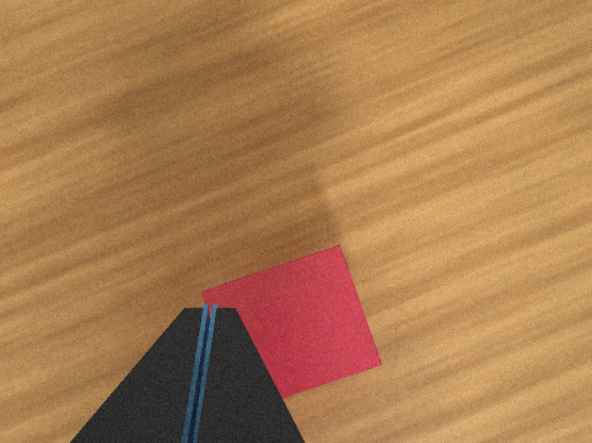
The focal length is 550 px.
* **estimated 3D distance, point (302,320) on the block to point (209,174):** 89 millimeters
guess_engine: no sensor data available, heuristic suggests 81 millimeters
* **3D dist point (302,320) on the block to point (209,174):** 89 millimeters
